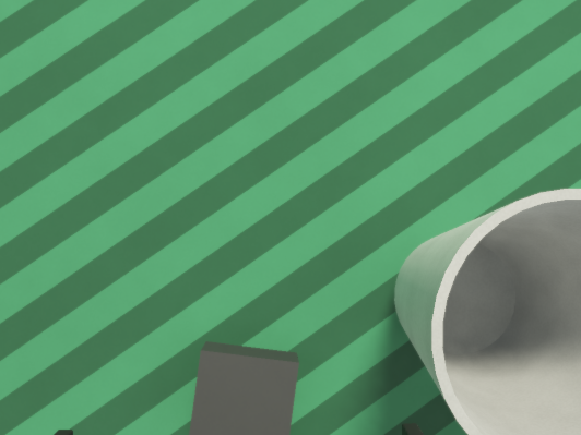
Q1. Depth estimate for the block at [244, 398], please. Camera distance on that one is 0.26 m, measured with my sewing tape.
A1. 0.26 m

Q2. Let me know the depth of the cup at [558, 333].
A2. roughly 0.245 m

